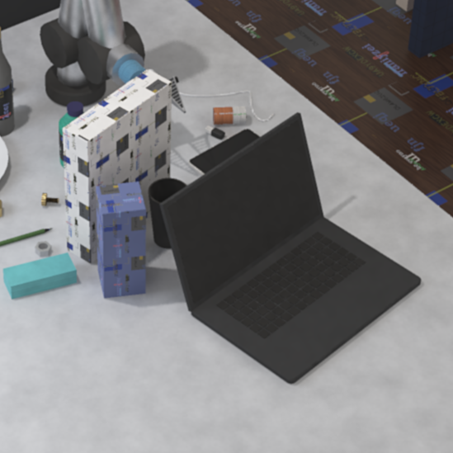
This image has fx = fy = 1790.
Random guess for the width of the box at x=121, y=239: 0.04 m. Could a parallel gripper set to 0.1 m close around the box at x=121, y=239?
Yes
